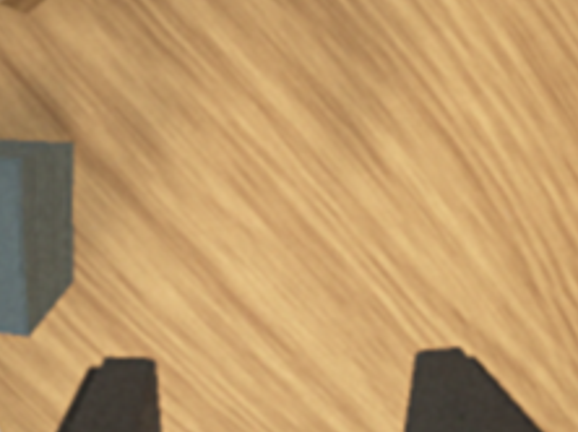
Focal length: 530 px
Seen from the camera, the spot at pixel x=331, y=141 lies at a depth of 17.1 cm.
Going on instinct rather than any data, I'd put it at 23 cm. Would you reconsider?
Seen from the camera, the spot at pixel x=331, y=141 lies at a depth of 17.1 cm.
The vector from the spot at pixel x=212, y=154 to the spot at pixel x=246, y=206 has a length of 2 cm.
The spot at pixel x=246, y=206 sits 17.3 cm from the camera.
